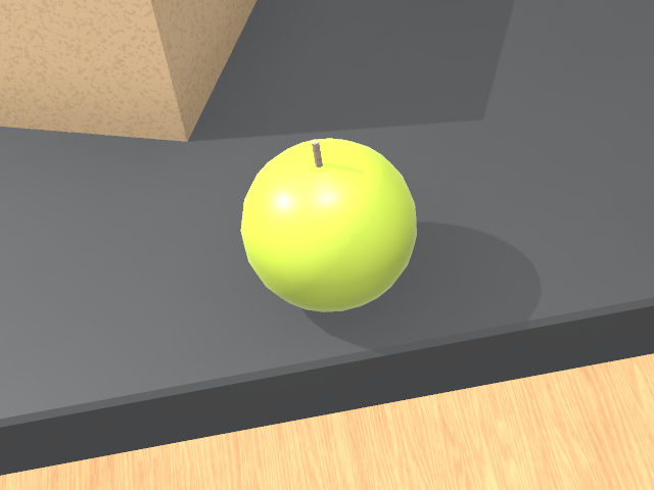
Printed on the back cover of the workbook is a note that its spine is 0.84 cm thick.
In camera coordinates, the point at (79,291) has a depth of 47 cm.
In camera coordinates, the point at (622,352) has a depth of 45 cm.
